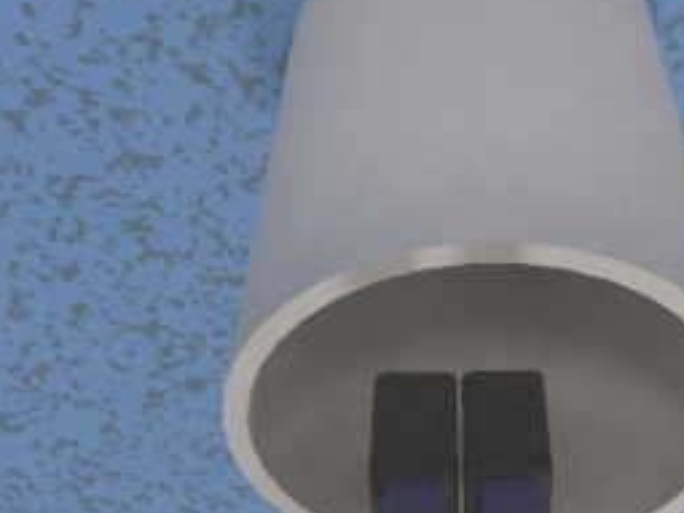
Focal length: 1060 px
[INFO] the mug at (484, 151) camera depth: 4.8 inches
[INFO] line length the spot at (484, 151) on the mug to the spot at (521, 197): 0.3 inches
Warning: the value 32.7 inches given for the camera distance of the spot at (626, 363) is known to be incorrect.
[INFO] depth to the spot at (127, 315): 9.5 inches
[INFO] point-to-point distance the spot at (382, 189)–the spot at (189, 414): 6.2 inches
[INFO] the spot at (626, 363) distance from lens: 6.4 inches
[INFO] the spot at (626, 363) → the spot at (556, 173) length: 2.2 inches
